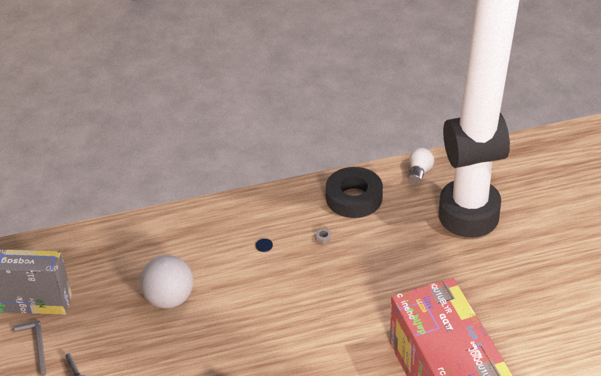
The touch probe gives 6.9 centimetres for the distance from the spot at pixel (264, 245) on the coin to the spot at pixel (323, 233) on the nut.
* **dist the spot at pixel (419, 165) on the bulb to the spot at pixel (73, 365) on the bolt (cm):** 46.4
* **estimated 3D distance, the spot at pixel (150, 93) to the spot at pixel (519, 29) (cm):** 84.5
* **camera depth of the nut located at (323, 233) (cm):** 133.4
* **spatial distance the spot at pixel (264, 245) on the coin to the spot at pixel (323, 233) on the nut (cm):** 6.9
